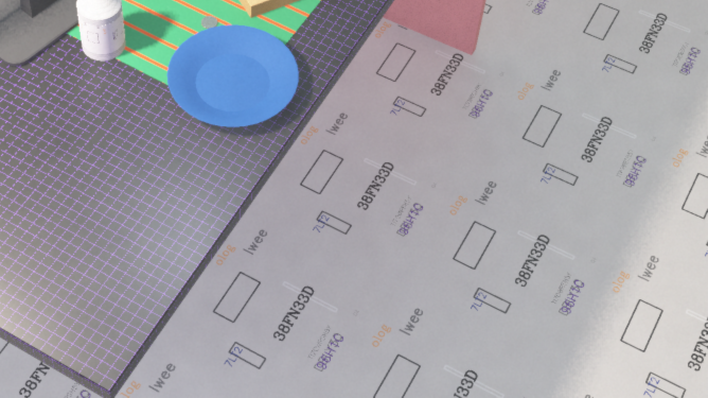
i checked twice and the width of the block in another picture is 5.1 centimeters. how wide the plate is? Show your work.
Distance from the camera ≈ 193.4 cm
Endpoints: (167, 75), (298, 75)
Size in pixels = 298 − 167 = 131 px
Focal length ≈ 1350 px
True size = distance from the camera × size in pixels / focal length = 193.4 × 131 / 1350 = 18.8 cm
